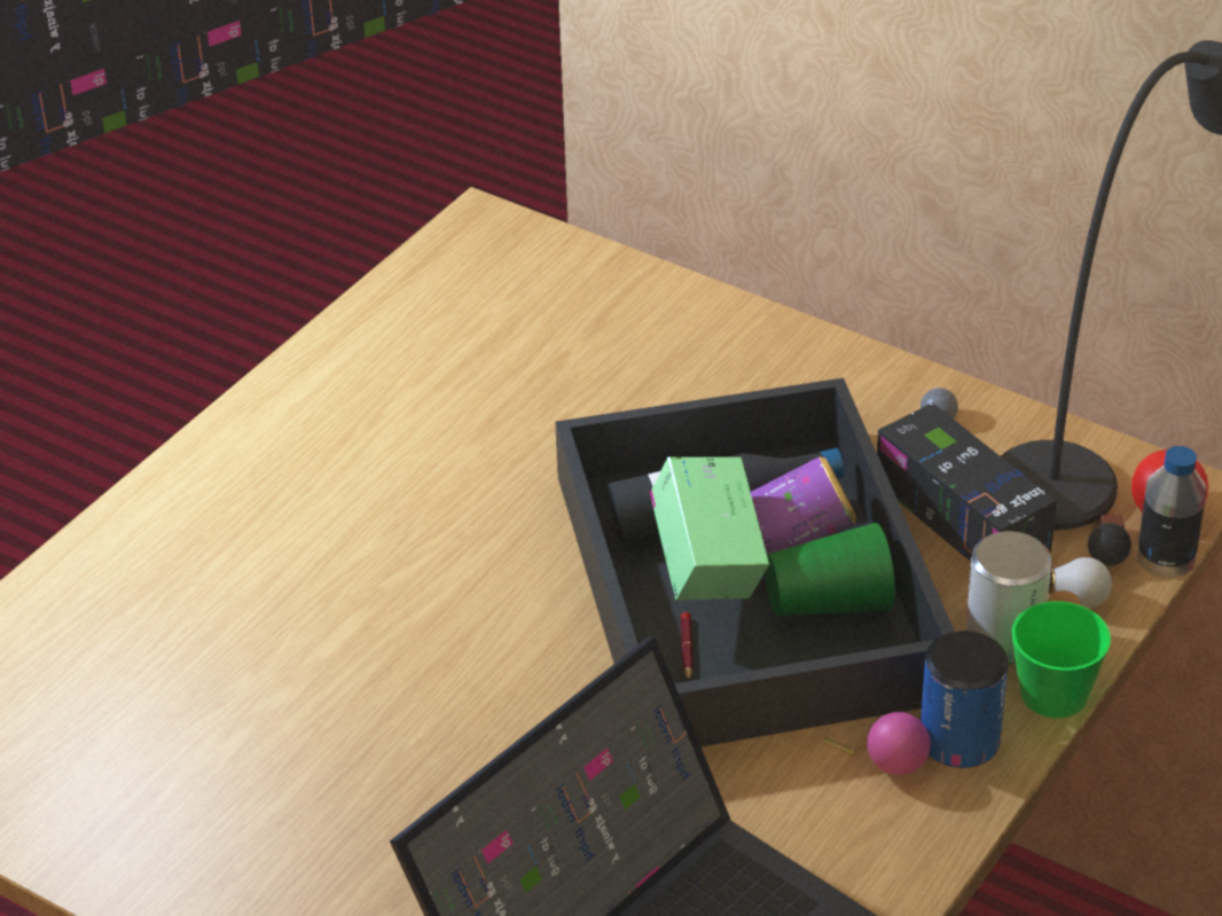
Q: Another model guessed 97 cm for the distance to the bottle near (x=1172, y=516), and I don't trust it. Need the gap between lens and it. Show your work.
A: Actual span ≈ 5.7 cm
Endpoints: (1143, 507), (1201, 516)
Span in the image = √((1201 − 1143)² + (516 − 507)²) = 59 px
Focal length ≈ 2800 px
Distance from the camera = focal length × actual span / span in the image = 2800 × 5.7 / 59 = 270.5 cm
